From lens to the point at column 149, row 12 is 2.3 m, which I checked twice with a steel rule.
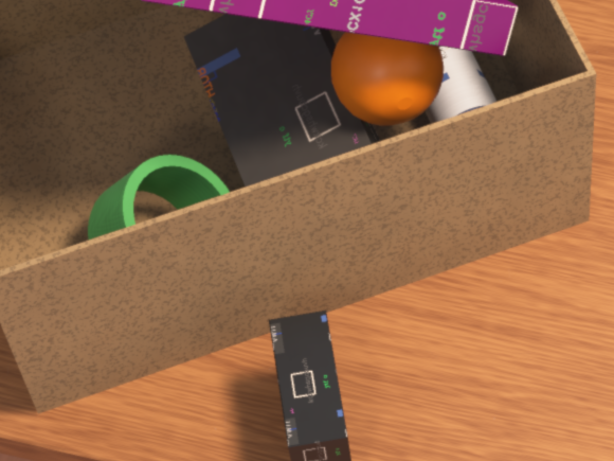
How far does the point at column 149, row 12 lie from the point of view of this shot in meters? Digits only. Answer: 2.3
